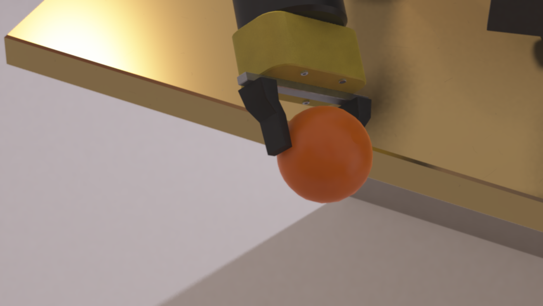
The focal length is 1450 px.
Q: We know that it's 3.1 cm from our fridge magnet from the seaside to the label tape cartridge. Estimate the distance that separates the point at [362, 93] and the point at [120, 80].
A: 18.9 cm
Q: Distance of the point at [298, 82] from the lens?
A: 91.1 cm
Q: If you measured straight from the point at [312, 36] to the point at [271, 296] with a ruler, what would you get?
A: 128.4 cm
